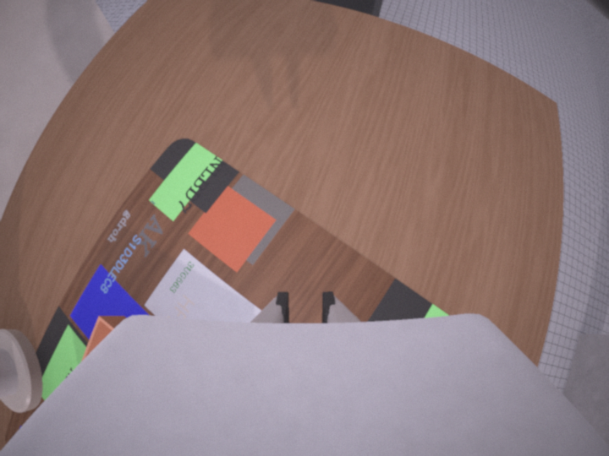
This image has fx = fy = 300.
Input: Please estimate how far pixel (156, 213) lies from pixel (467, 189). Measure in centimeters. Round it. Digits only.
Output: 27
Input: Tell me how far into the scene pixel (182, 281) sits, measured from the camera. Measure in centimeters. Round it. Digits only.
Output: 22
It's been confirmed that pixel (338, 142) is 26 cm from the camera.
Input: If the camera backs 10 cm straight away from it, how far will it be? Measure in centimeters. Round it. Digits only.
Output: 36
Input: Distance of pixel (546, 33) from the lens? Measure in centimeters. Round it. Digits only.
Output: 149
